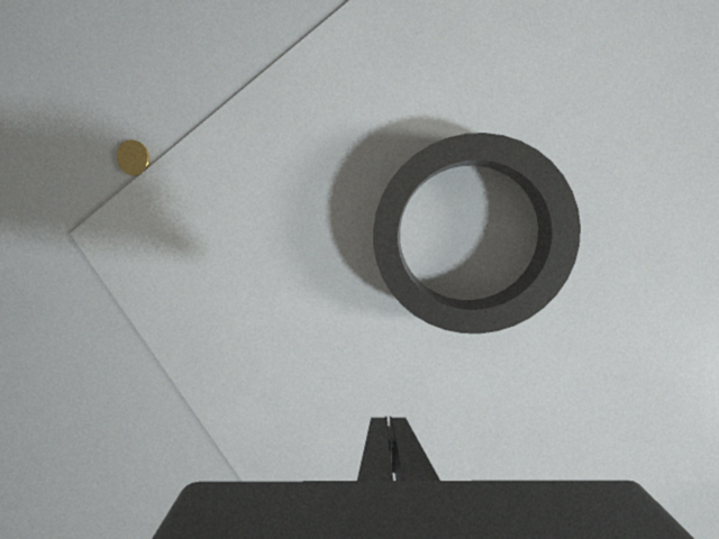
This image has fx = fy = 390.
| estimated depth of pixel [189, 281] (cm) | 25.4 |
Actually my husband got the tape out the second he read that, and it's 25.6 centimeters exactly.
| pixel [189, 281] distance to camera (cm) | 25.6 |
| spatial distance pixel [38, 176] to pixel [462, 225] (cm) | 27.9 |
